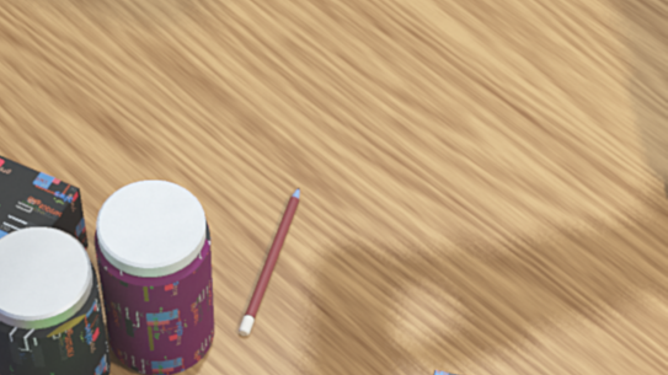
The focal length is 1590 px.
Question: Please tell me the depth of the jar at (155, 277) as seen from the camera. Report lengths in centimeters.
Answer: 110.5 cm

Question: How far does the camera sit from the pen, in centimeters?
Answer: 126.2 cm

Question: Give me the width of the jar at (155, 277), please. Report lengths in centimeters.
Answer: 8 cm

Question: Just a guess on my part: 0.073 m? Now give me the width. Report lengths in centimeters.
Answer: 8 cm

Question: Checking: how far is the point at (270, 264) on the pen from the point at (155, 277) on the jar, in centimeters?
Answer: 17.6 cm

